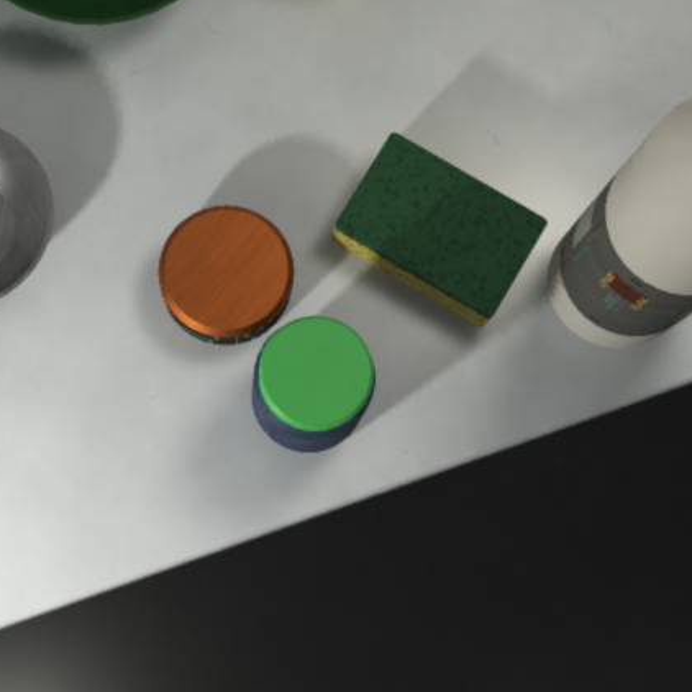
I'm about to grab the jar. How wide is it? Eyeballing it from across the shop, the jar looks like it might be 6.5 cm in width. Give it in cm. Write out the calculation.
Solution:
Depth ≈ 86.3 cm
Edges: (253, 384), (374, 384)
Apparent size = 374 − 253 = 121 px
Focal length ≈ 1520 px
True size = depth × apparent size / focal length = 86.3 × 121 / 1520 = 6.9 cm
